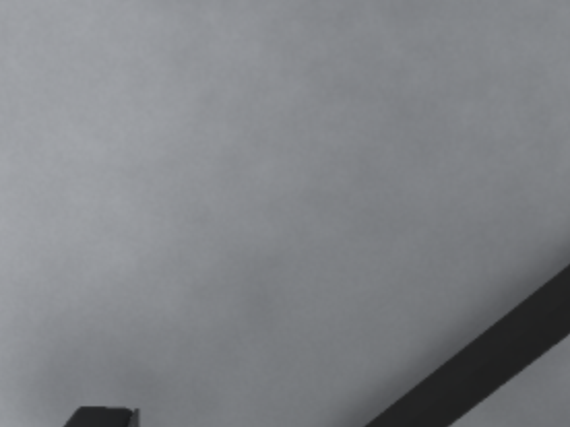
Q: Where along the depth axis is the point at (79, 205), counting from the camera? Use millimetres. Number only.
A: 129
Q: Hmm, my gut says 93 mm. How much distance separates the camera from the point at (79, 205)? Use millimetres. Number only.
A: 129
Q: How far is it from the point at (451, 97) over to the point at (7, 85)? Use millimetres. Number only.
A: 64
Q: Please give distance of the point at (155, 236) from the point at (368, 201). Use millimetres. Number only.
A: 33
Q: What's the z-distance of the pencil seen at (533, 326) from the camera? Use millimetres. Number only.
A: 121
